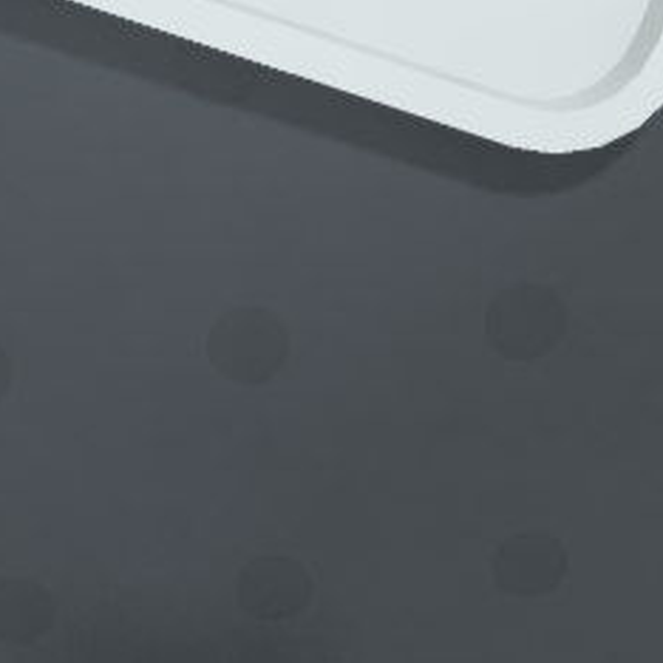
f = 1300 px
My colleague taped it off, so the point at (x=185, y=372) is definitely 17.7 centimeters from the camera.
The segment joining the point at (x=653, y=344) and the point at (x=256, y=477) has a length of 5.8 centimeters.
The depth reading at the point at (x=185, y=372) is 17.7 centimeters.
